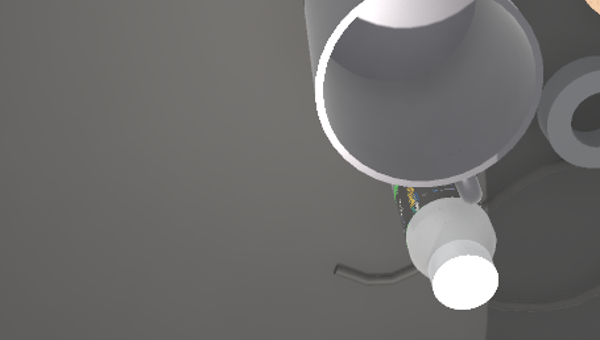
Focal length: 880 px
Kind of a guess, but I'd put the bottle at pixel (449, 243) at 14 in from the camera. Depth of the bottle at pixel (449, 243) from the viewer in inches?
16.2
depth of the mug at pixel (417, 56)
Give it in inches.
18
